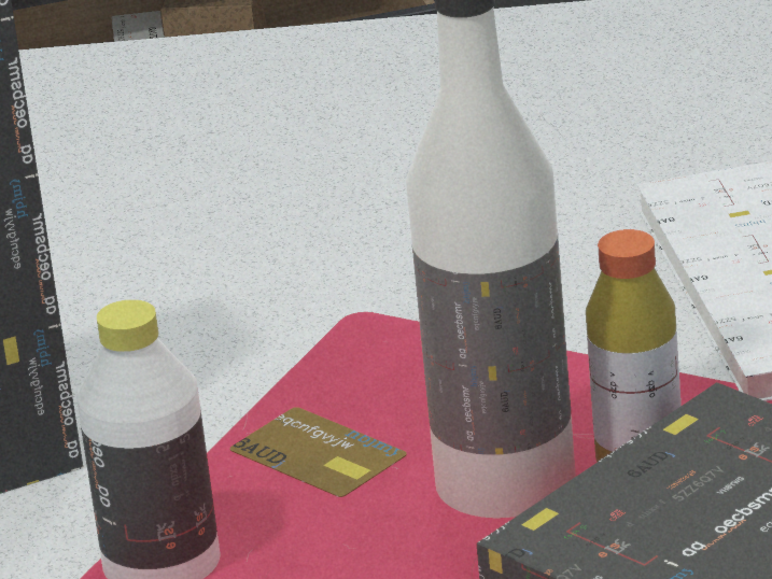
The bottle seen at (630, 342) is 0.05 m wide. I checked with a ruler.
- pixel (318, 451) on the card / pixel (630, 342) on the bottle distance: 0.21 m
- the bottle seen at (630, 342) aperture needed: 0.05 m
